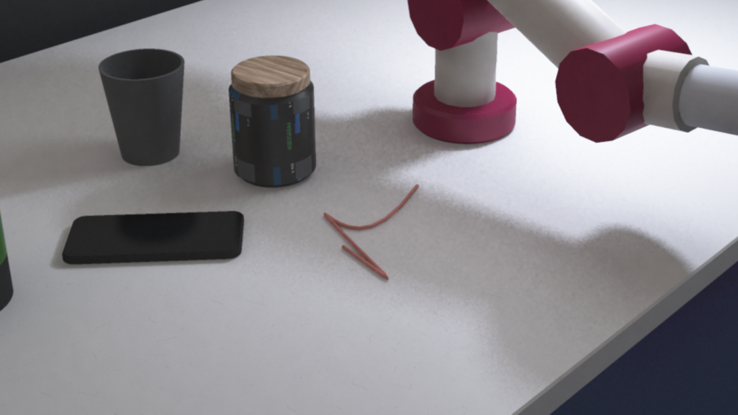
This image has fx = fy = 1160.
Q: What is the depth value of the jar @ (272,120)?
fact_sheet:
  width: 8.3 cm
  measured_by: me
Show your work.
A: Physical size = 8.3 cm (from the question)
Endpoints: (230, 123), (314, 119)
Size in the image = sqrt((314 - 230)^2 + (123 - 119)^2) = 84 px
Depth = focal length * physical size / size in the image = 1160 * 8.3 / 84 = 114.6 cm
